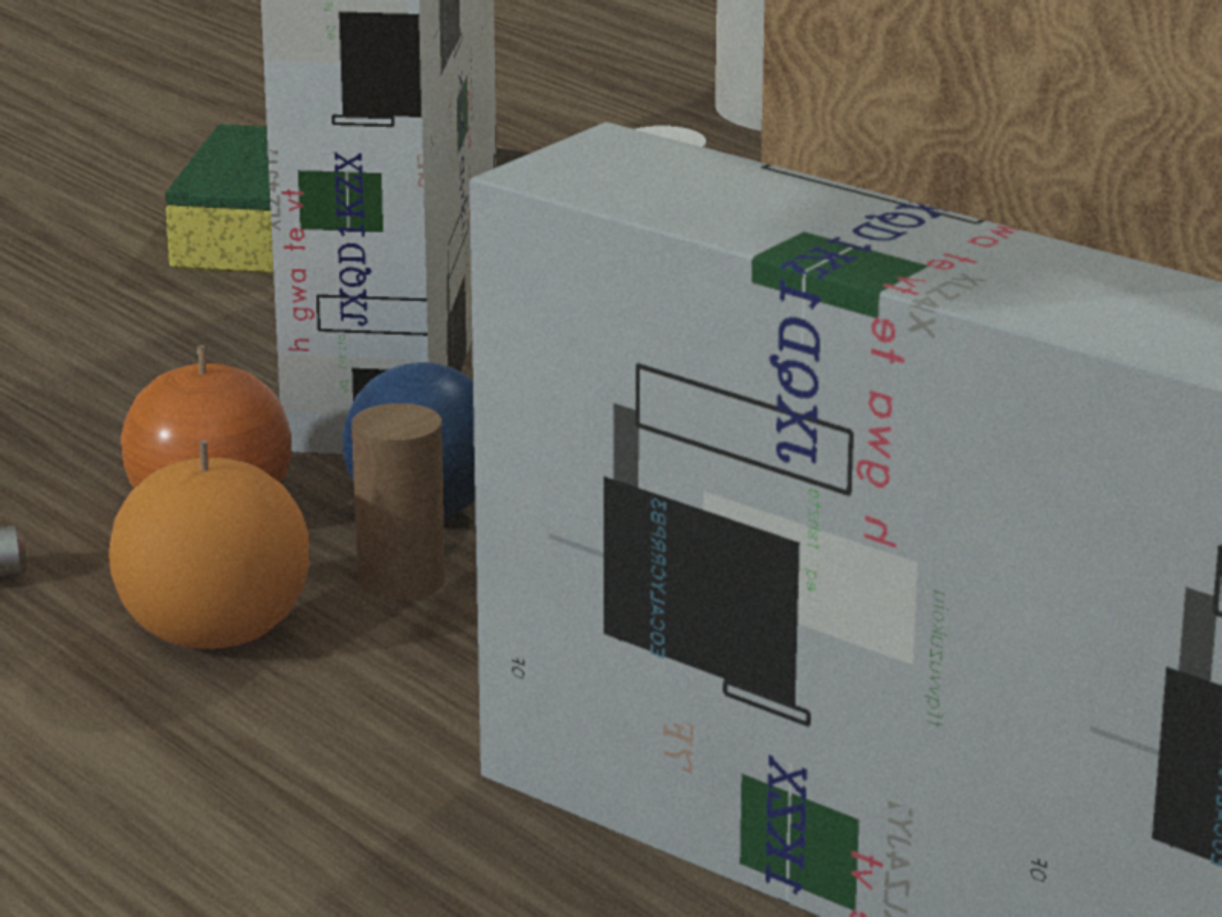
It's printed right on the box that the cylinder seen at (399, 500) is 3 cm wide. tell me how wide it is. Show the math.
Real size ≈ 3.0 cm (from the question)
There's nothing to calculate: the width is 3.0 cm.
